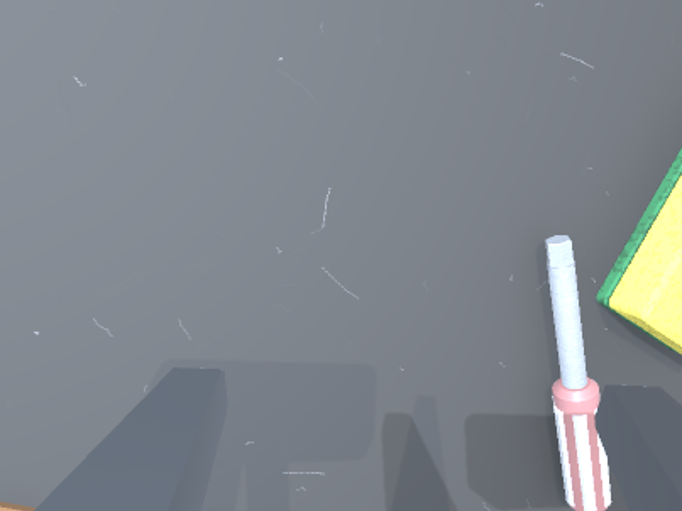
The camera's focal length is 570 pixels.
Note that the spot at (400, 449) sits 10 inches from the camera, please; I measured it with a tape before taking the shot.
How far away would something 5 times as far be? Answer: That would be 50 inches.
